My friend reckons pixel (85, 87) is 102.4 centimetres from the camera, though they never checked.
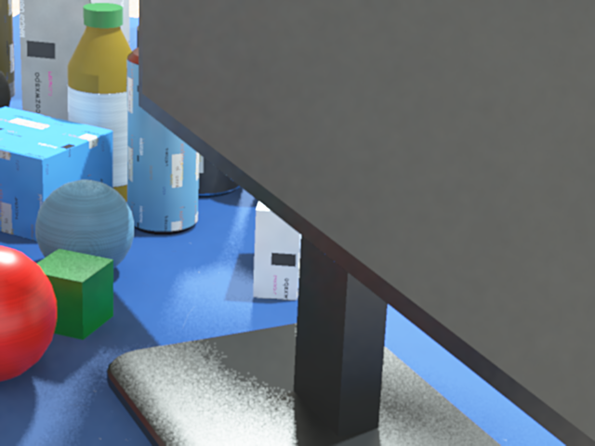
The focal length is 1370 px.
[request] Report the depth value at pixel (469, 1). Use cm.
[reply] 54.9 centimetres
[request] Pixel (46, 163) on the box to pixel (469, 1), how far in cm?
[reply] 49.4 centimetres
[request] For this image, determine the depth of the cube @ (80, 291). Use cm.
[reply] 83.8 centimetres
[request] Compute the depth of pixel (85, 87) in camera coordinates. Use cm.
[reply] 103.9 centimetres
